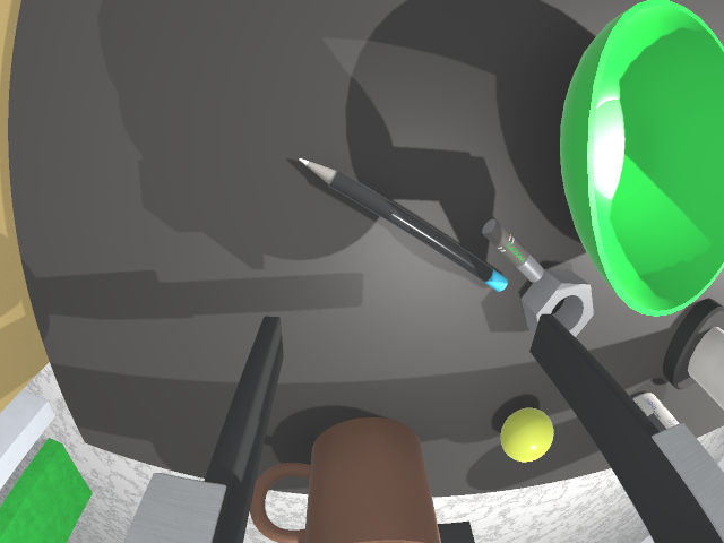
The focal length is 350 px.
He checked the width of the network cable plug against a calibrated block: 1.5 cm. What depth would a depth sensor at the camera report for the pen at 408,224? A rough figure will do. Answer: 16 cm.
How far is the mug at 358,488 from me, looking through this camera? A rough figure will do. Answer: 17 cm.
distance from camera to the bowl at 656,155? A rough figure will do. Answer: 16 cm.
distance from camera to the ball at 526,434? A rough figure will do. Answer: 20 cm.
